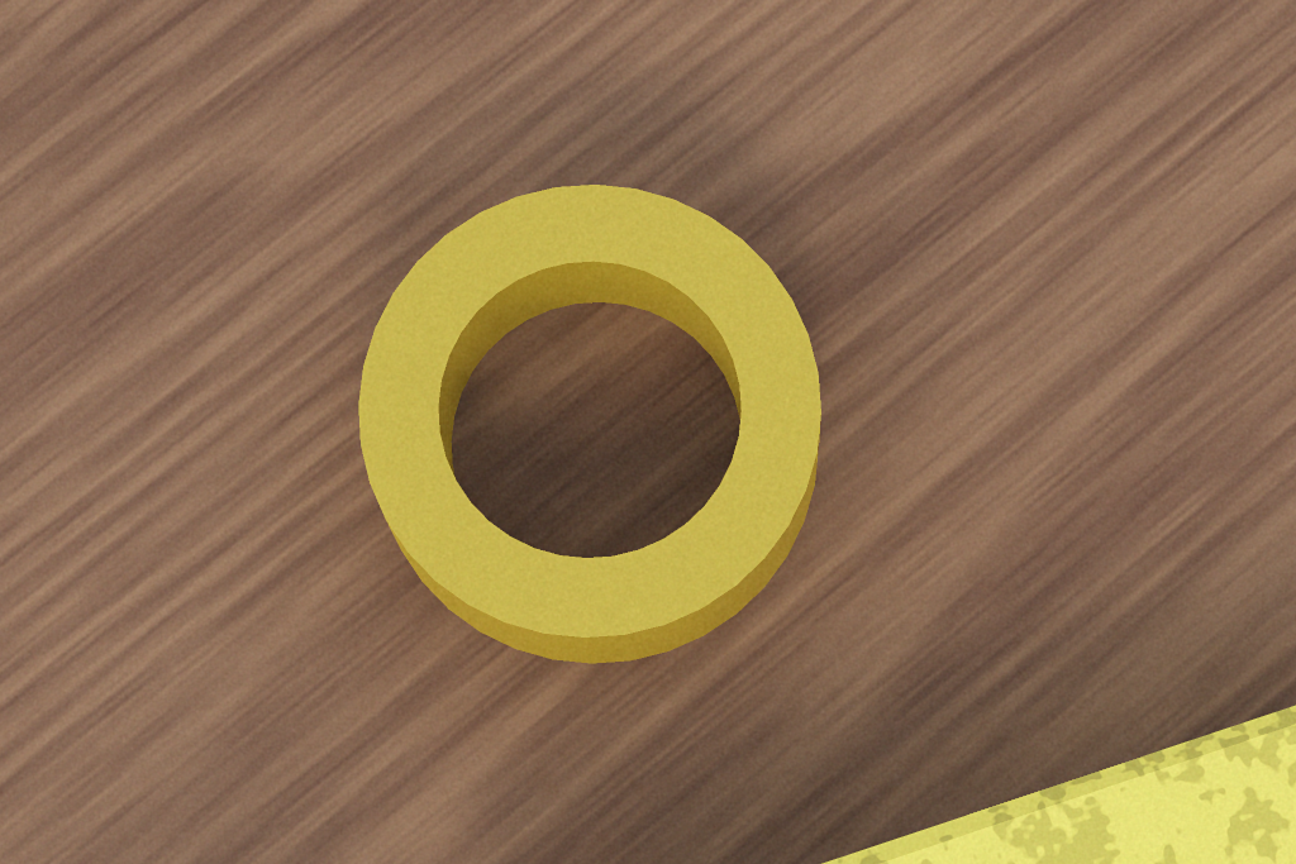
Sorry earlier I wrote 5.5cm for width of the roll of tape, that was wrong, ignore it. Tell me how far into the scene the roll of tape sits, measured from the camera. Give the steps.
True size ≈ 4.8 cm
Edge pixels: (385, 515), (805, 329)
Size in pixels = √((805 - 385)² + (515 - 329)²) = 459 px
Focal length ≈ 4170 px
Distance from the camera = focal length · true size / size in pixels = 4170 · 4.8 / 459 = 43.6 cm
